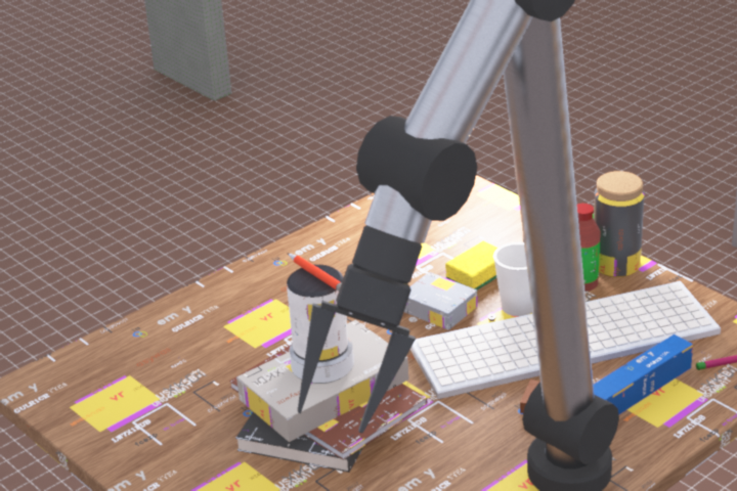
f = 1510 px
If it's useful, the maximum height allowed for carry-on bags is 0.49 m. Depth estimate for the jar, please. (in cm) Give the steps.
Actual size ~ 6.9 cm
Endpoints: (596, 224), (642, 224)
Size in the image = 642 - 596 = 46 px
Depth = focal length * actual size / size in the image = 1510 * 6.9 / 46 = 226.5 cm
